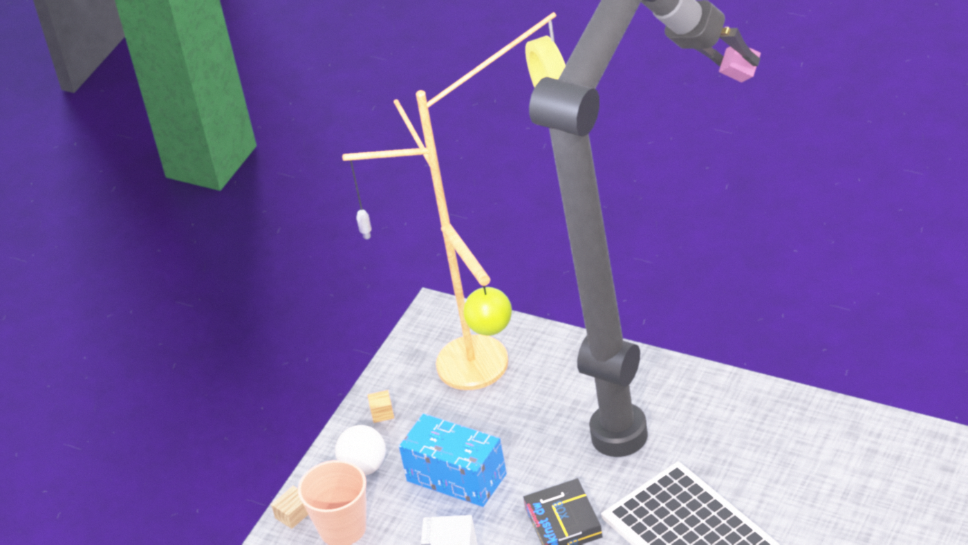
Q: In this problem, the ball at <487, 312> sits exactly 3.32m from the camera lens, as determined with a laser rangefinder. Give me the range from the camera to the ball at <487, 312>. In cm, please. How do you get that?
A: Depth = 332.0 cm (as stated)
There's nothing to calculate: the depth is 332.0 cm.
